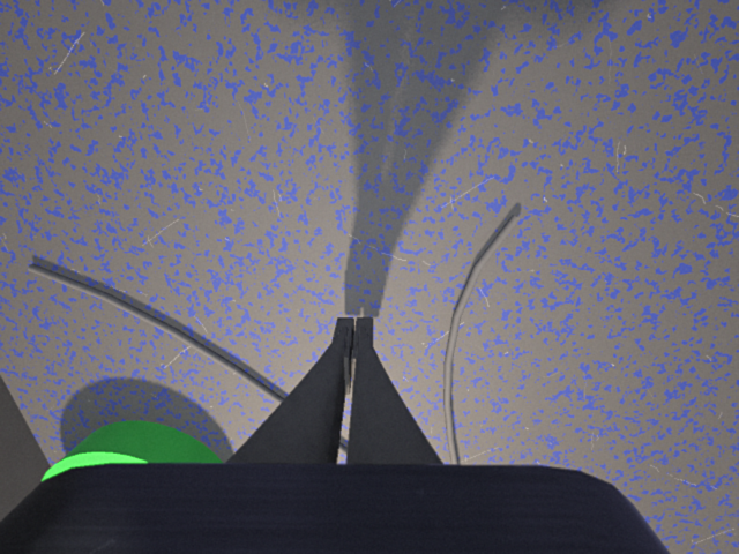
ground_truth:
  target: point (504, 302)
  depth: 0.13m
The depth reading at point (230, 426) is 0.16m.
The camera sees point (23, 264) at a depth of 0.141m.
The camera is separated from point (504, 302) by 0.13m.
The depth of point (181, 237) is 0.132m.
